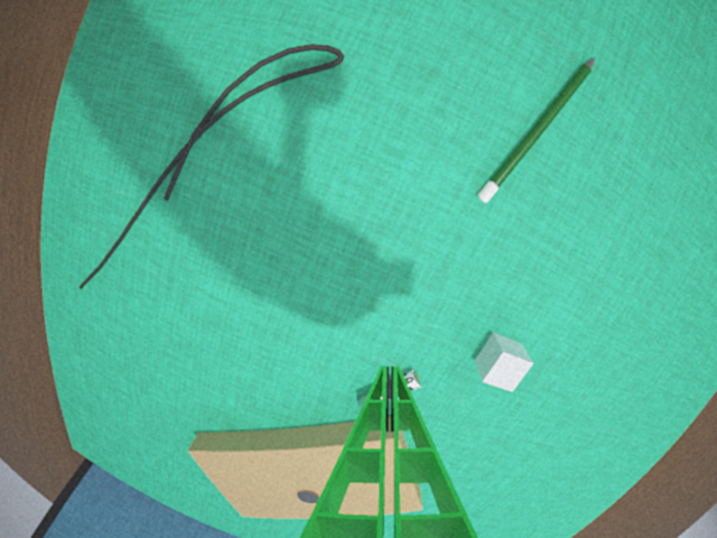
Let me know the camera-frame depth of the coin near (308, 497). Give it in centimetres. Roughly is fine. 29 centimeters
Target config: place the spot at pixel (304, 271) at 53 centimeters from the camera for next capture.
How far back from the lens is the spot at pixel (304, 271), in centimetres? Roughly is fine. 24 centimeters
